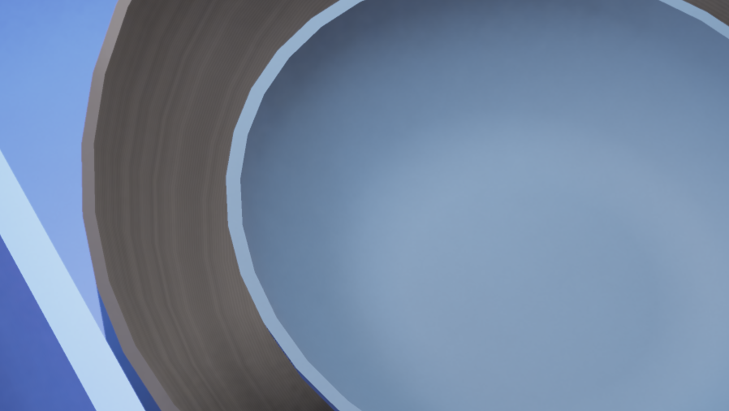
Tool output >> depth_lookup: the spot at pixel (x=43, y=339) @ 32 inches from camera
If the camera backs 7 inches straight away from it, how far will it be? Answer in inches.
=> 39 inches
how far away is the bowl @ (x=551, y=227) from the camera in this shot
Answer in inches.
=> about 35.2 inches
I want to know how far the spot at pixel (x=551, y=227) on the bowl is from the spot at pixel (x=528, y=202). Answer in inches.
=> about 0.4 inches
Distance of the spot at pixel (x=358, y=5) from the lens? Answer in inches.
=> about 34.8 inches
